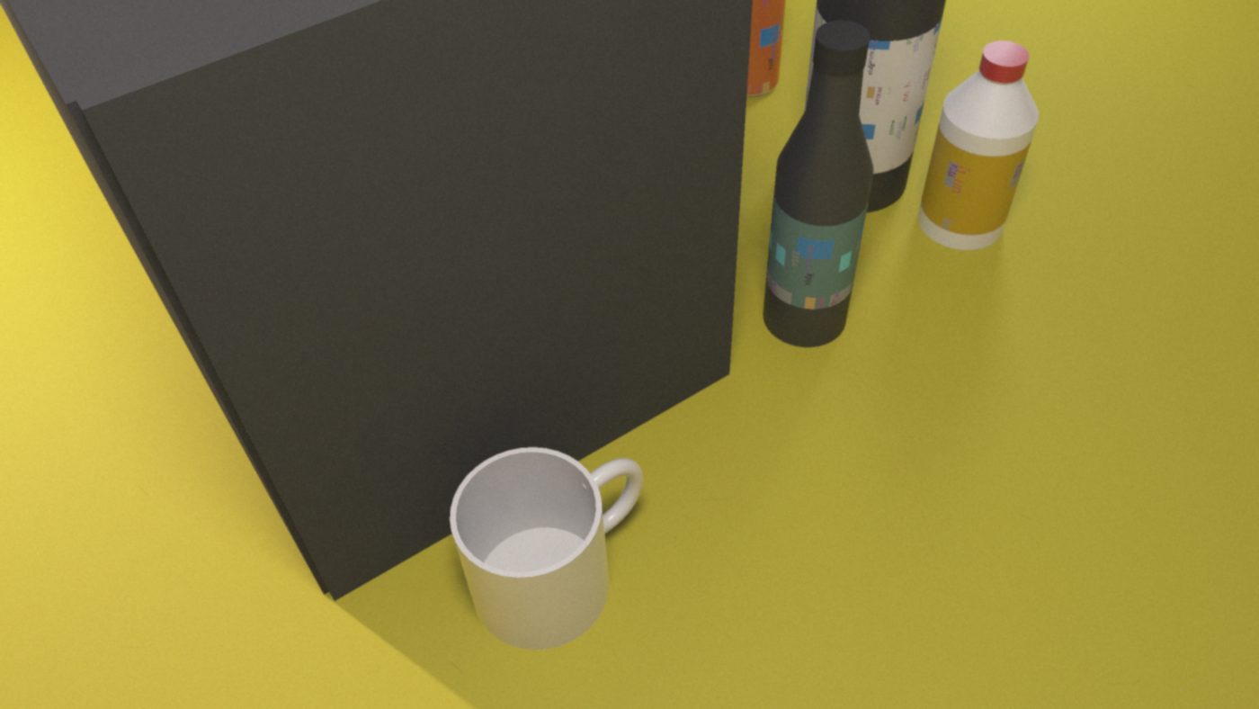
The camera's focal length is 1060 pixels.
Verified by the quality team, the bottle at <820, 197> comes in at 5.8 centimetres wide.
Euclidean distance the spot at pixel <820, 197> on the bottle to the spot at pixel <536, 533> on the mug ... 26.8 centimetres
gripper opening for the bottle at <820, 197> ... 5.8 centimetres
